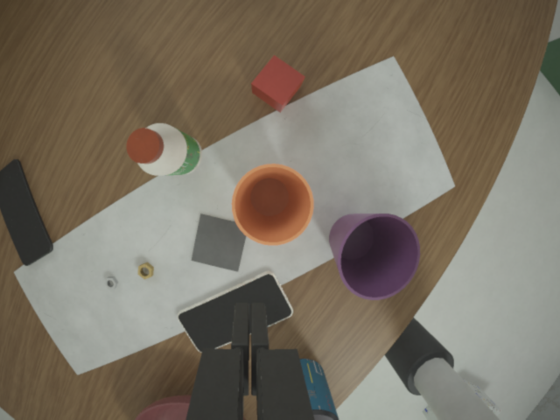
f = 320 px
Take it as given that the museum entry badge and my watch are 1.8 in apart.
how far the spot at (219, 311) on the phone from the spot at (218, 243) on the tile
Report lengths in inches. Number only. 3.6
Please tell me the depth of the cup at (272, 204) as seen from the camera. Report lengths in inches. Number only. 15.6
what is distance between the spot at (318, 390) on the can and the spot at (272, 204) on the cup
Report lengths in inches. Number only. 9.5
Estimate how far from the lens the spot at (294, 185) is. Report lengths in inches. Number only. 13.4
